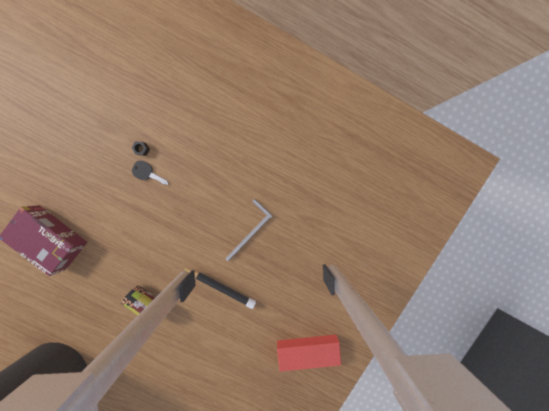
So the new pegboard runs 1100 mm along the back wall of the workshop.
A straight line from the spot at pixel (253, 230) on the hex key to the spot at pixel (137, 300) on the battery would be 169 mm long.
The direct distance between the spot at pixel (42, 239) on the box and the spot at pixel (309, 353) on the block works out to 366 mm.
